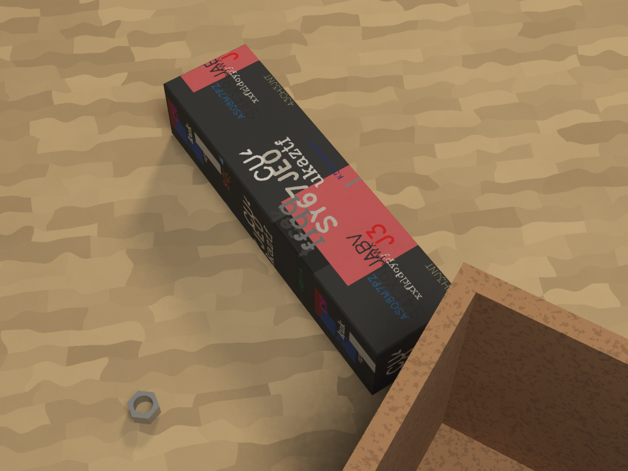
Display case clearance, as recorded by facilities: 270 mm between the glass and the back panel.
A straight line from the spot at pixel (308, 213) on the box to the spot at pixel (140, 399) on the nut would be 114 mm long.
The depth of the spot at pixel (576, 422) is 411 mm.
